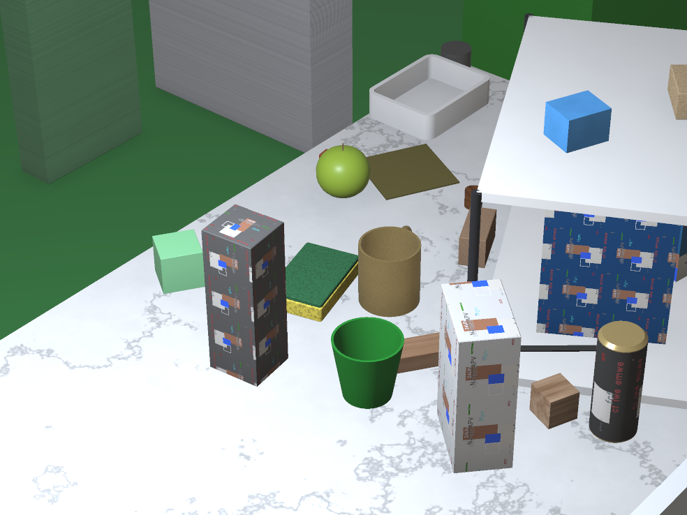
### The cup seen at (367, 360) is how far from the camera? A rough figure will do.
It's roughly 1.9 meters from the lens.

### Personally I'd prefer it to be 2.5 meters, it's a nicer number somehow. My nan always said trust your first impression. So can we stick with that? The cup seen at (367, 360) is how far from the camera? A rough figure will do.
It's roughly 1.9 meters from the lens.

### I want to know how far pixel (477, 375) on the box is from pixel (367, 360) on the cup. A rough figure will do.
Just about 0.2 meters.

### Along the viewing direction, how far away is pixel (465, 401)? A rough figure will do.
1.8 meters, roughly.

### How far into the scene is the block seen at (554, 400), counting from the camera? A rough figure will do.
1.9 meters from the camera.

